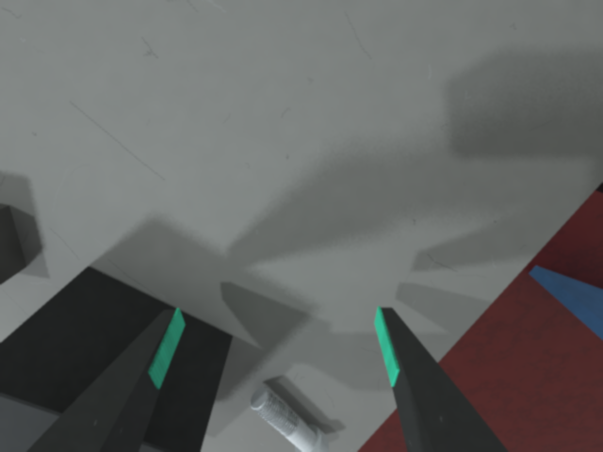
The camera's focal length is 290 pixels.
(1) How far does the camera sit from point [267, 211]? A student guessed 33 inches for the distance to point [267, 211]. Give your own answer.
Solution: 6 inches
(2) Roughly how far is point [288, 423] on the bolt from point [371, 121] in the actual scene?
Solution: 8 inches
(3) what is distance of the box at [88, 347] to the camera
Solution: 5 inches
